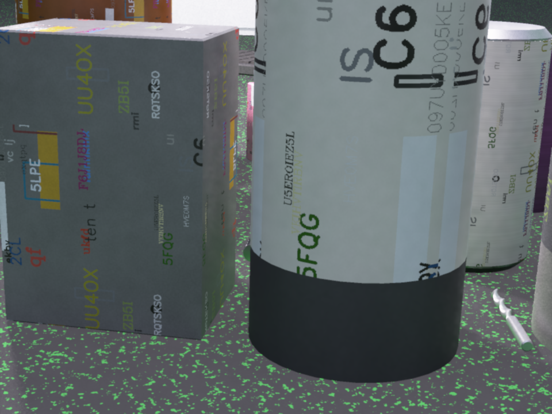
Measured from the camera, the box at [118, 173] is 35 centimetres away.
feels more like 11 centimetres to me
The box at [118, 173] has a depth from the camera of 35 centimetres.
